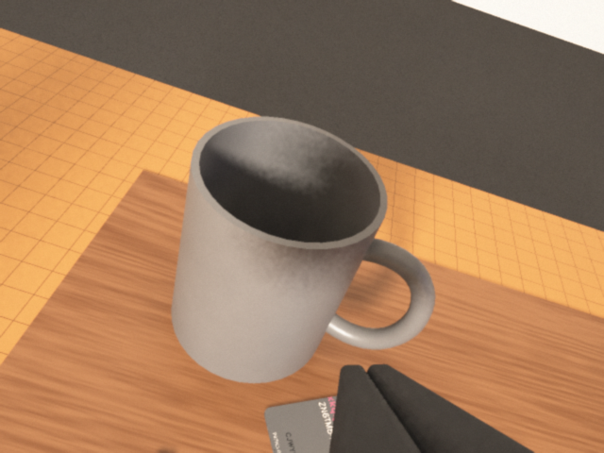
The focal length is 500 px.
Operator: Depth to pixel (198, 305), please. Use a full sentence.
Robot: In camera coordinates, pixel (198, 305) has a depth of 0.205 metres.
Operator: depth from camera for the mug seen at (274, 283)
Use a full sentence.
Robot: The camera sees the mug seen at (274, 283) at a depth of 0.18 metres.
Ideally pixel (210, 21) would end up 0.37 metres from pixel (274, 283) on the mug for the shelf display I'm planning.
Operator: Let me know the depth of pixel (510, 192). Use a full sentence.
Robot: The depth of pixel (510, 192) is 2.249 metres.
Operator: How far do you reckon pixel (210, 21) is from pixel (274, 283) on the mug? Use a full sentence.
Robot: Measured in 3D, the distance from pixel (274, 283) on the mug to pixel (210, 21) is 2.812 metres.
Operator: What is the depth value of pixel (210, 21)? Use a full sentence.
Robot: The range from the camera to pixel (210, 21) is 2.704 metres.
